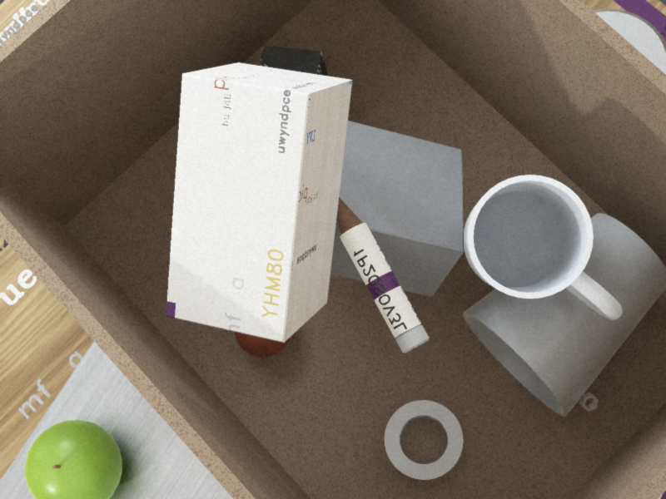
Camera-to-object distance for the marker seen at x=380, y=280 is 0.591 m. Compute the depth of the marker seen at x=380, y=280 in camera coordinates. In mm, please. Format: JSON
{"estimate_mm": 591}
